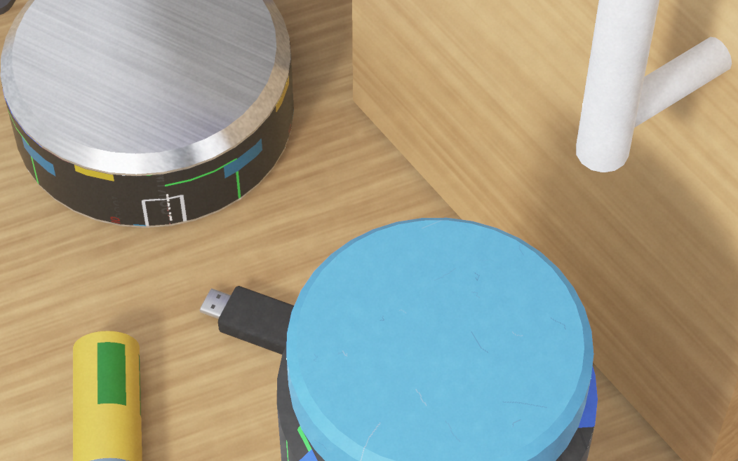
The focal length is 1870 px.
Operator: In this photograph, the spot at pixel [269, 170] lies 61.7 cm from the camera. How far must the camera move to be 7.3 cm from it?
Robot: 54.4 cm
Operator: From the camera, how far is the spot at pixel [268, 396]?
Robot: 57.6 cm
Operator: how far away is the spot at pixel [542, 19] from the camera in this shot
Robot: 49.4 cm
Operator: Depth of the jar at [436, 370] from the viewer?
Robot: 40.1 cm
